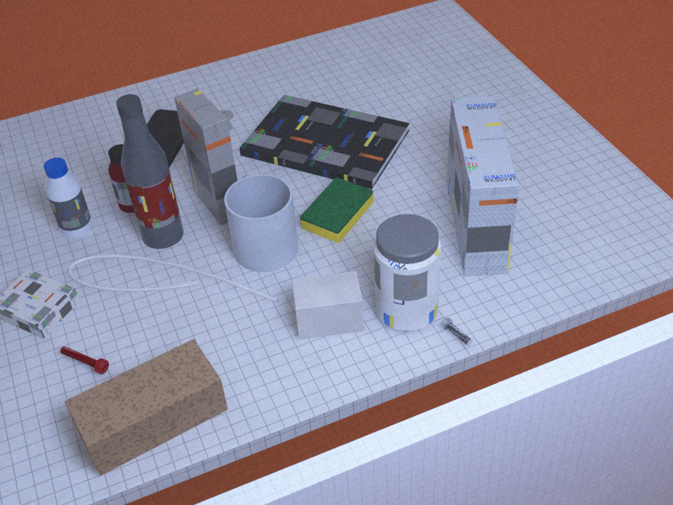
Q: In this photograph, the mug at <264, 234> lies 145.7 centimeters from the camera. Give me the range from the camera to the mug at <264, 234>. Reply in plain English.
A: The camera is 145.7 centimeters from the mug at <264, 234>.
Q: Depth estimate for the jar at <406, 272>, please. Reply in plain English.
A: It's 130.7 centimeters away.
